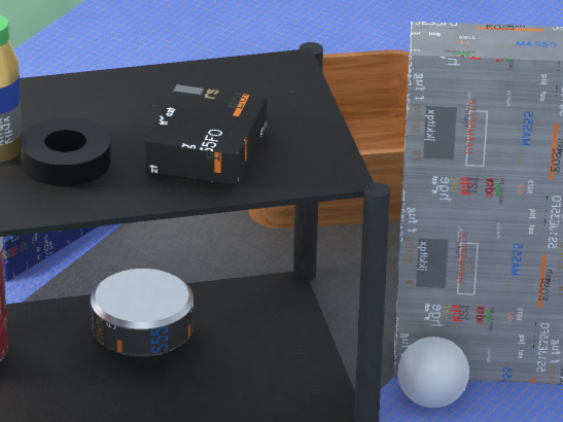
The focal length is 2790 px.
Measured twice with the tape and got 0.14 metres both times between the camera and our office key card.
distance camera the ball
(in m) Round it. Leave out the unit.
2.2
